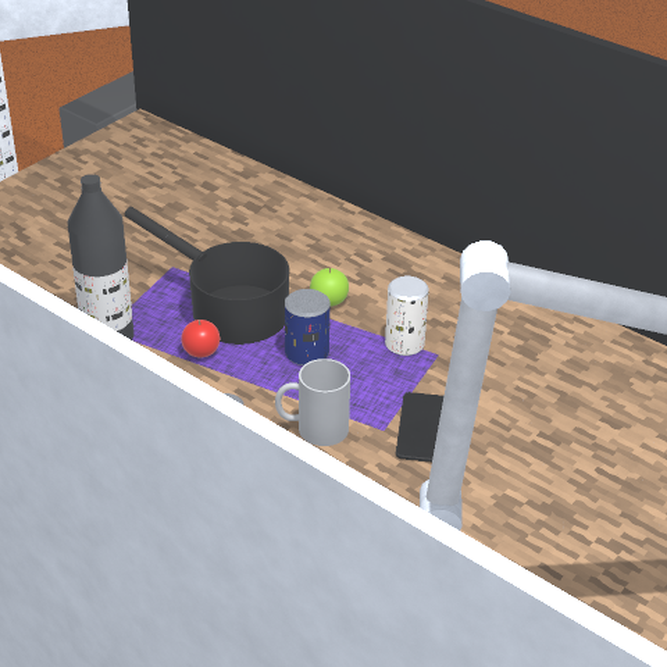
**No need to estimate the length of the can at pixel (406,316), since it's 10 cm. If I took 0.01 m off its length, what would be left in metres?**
0.09 m

